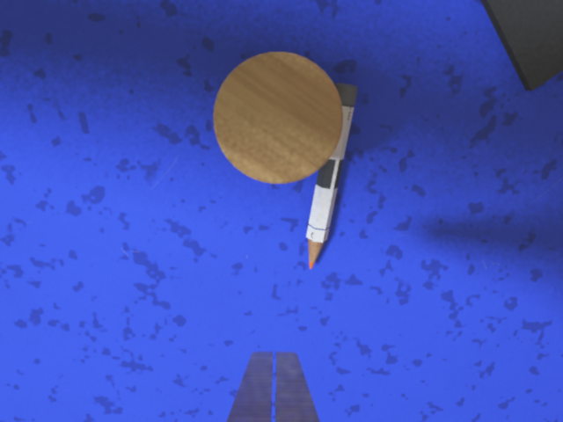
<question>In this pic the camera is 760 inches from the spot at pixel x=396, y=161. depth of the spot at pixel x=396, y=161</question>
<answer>Roughly 7.3 inches. The 760 inches figure must have the wrong number or unit.</answer>
